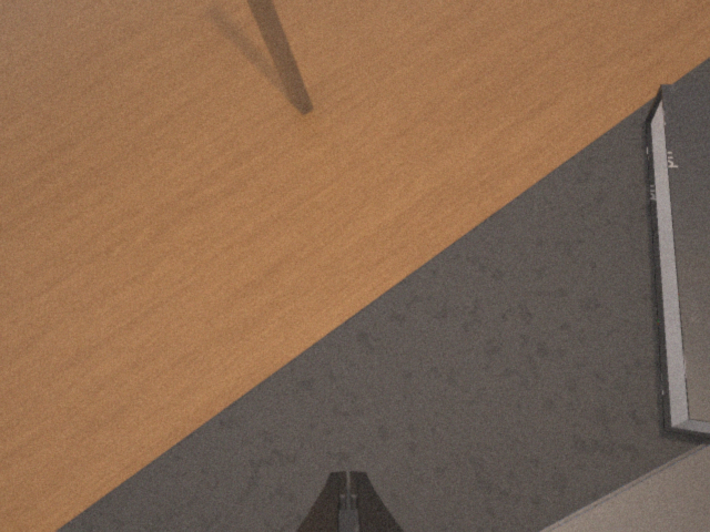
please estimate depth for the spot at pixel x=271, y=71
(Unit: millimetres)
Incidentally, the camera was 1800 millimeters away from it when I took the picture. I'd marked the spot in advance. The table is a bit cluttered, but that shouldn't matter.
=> You said it's 1800 millimeters.
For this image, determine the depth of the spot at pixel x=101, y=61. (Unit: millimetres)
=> It's 2091 millimeters away.
